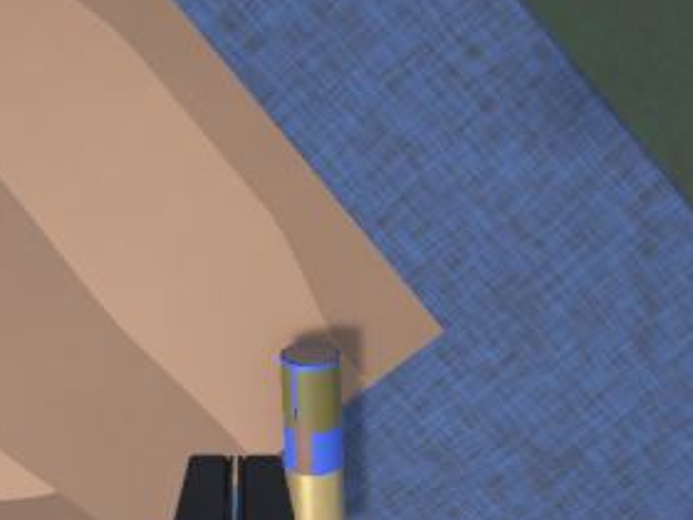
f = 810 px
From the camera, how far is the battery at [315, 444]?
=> The depth of the battery at [315, 444] is 24.7 centimeters.
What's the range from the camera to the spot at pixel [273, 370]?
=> Along the camera's viewing axis, the spot at pixel [273, 370] is 25.9 centimeters out.
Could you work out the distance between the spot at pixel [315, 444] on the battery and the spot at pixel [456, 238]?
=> Straight-line distance, the spot at pixel [315, 444] on the battery to the spot at pixel [456, 238]: 7.5 centimeters.
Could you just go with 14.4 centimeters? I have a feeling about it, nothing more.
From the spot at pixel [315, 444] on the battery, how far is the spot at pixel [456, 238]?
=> A straight line from the spot at pixel [315, 444] on the battery to the spot at pixel [456, 238] would be 7.5 centimeters long.
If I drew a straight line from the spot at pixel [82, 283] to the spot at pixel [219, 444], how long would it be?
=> The segment joining the spot at pixel [82, 283] and the spot at pixel [219, 444] has a length of 6.9 centimeters.
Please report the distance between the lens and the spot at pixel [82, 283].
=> Relative to the camera, the spot at pixel [82, 283] sits at a depth of 24.4 centimeters.
